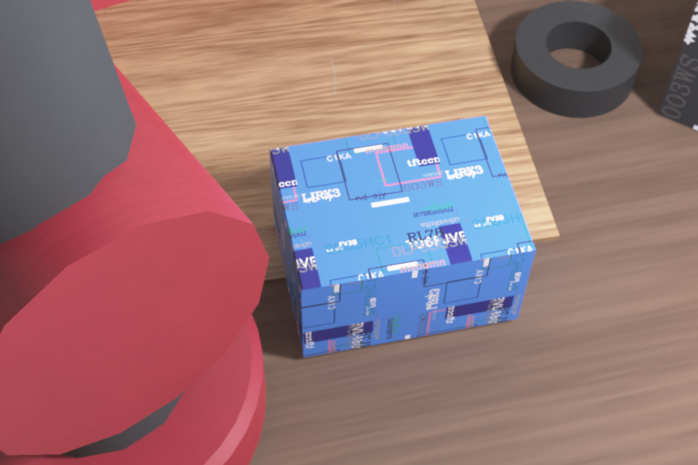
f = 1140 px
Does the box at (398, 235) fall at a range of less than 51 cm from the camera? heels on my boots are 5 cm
yes
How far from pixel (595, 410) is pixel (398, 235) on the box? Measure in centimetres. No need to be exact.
Just about 11 cm.
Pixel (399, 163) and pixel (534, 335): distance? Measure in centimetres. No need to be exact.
Looks like 9 cm.
